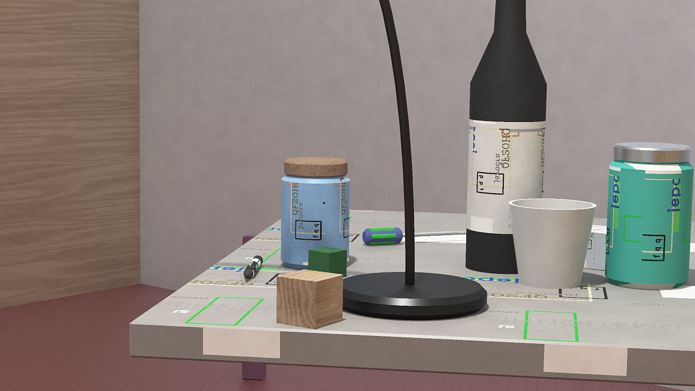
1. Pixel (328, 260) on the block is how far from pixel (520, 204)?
About 0.193m
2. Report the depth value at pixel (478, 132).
About 1.323m
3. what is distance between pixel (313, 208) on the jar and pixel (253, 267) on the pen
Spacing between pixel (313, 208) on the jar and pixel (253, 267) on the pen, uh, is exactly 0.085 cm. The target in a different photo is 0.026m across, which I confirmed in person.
About 0.085m, going by the photo. Is 0.085 cm a typo?
